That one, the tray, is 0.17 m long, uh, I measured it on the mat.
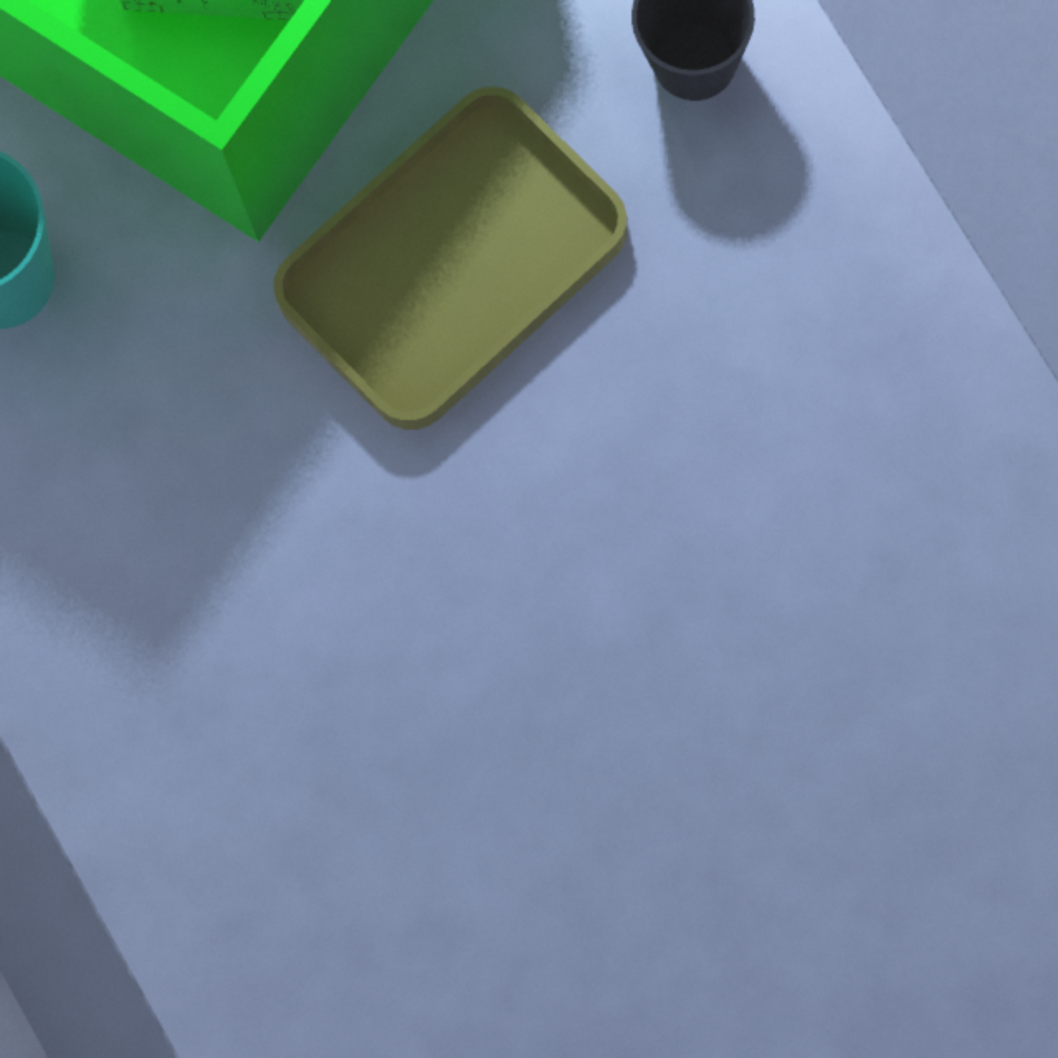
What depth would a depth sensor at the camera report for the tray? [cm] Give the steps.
Real span ≈ 17.0 cm, as given
Edges: (332, 366), (570, 147)
Span in the image = √((570 − 332)² + (366 − 147)²) = 323 px
Focal length ≈ 3910 px
Distance = focal length × real span ÷ span in the image = 3910 × 17.0 ÷ 323 = 205.8 cm
